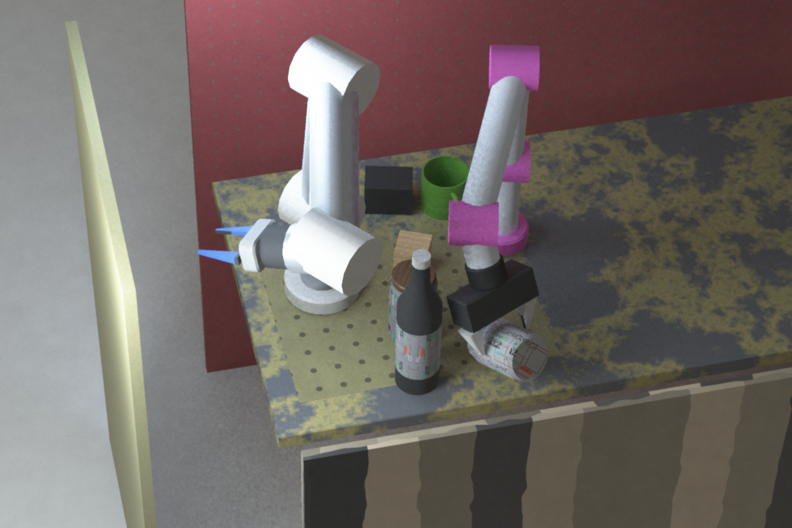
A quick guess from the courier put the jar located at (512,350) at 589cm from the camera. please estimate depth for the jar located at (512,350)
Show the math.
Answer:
Actual span ≈ 11.5 cm
Opposite edges: (482, 336), (544, 366)
Span in the image = √((544 − 482)² + (366 − 336)²) = 69 px
Focal length ≈ 2370 px
Distance = focal length × actual span / span in the image = 2370 × 11.5 / 69 = 395.0 cm
